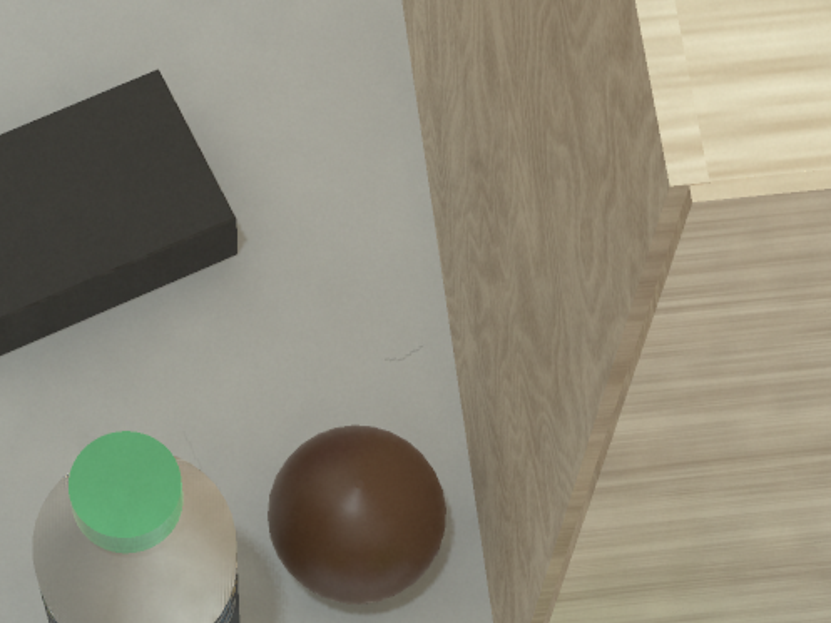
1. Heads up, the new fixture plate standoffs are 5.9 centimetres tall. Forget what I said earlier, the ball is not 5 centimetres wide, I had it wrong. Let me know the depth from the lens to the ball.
80 centimetres.
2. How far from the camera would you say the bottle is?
71 centimetres.
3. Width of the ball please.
6 centimetres.
